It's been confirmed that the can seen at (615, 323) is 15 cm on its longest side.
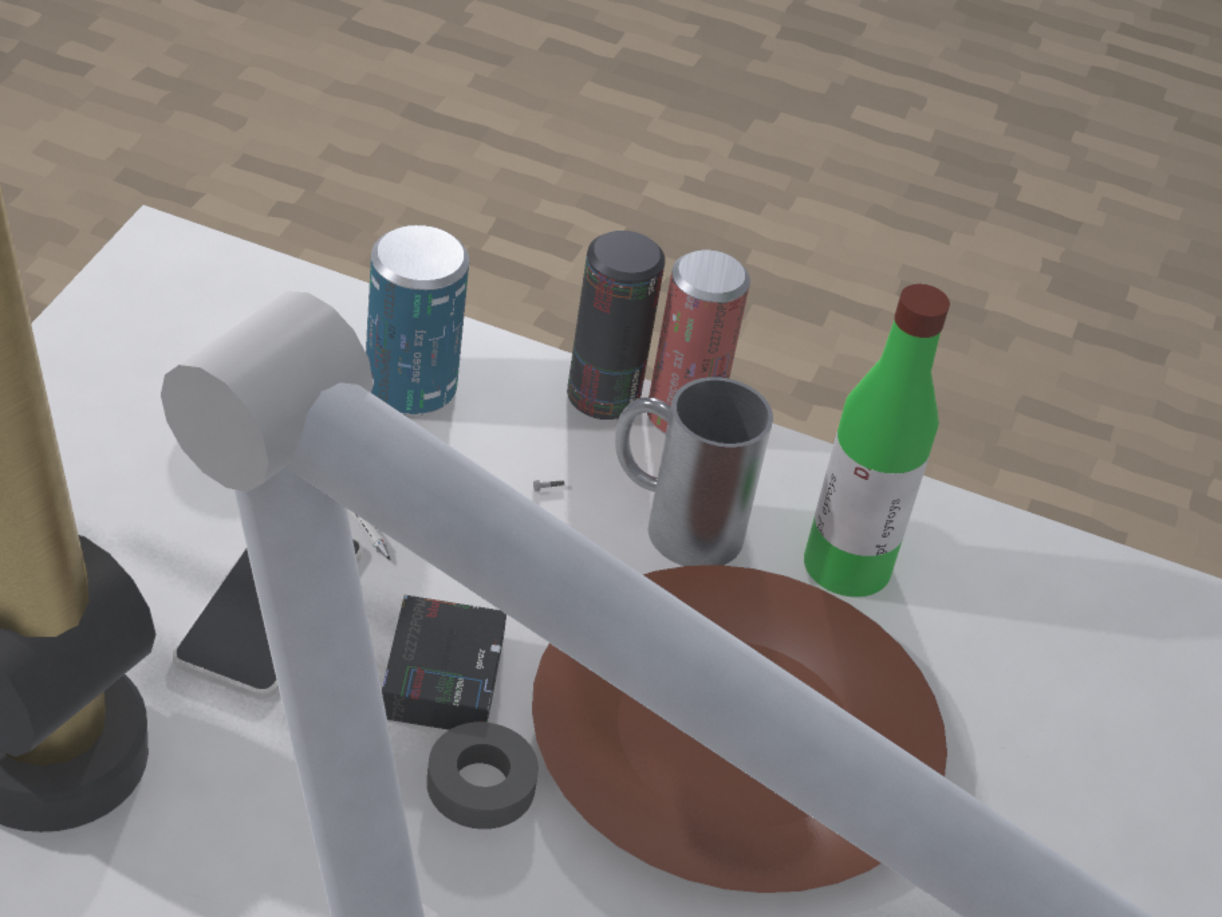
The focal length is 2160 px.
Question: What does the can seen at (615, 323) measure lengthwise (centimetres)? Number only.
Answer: 15

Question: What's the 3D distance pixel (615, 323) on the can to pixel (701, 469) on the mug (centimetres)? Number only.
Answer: 15

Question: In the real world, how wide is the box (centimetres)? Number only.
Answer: 7

